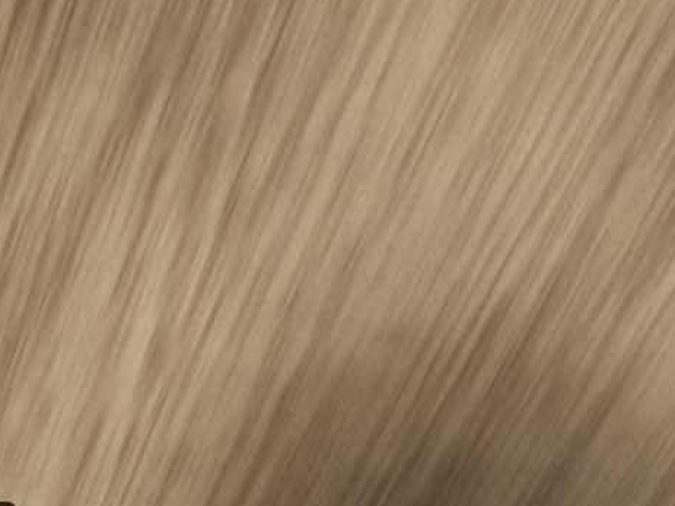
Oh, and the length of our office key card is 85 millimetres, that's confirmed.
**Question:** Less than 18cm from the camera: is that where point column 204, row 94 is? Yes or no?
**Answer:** yes

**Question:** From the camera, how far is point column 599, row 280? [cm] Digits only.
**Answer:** 14.3

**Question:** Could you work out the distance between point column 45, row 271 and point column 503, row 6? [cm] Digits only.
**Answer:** 9

